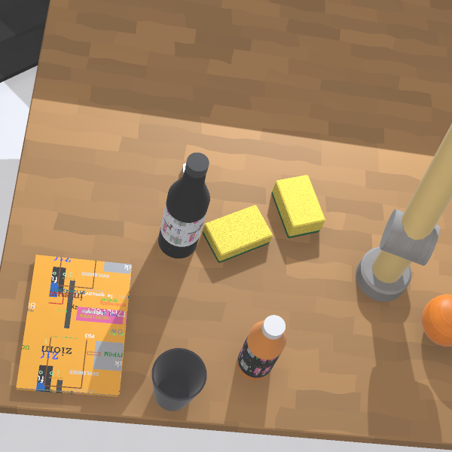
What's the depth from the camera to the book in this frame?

~1.35 m

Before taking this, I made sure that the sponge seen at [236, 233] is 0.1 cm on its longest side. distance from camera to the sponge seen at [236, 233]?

~1.46 m

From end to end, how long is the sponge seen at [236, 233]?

I think there's been a mix-up: it looks like 0.1 m, not 0.1 cm.

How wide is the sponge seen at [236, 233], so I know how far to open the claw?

~0.06 m

